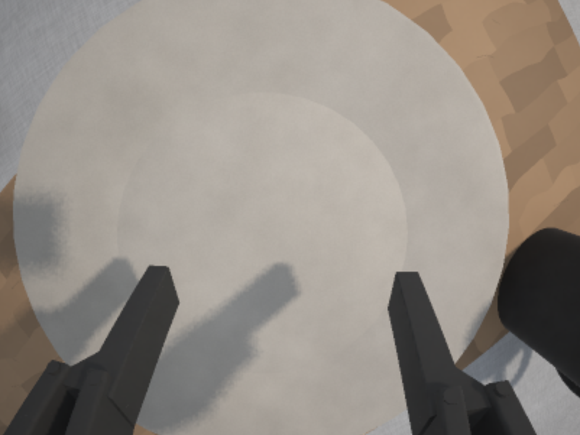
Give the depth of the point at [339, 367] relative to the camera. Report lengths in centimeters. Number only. 18.8
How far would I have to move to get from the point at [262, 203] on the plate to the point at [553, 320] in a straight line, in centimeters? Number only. 16.9
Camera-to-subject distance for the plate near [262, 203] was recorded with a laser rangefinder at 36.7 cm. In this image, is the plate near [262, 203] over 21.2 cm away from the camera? Yes
